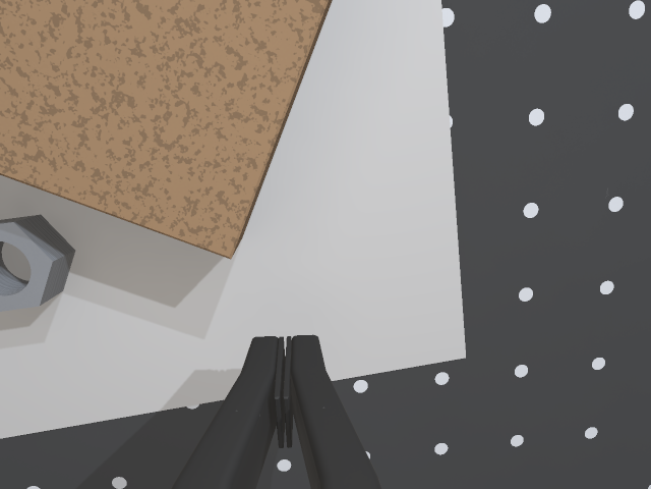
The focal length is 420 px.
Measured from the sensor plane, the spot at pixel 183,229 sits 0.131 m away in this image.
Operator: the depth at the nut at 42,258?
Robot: 0.146 m from the camera.
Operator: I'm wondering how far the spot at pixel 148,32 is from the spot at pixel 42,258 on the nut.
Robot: 0.086 m
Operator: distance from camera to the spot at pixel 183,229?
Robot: That's 0.131 m.
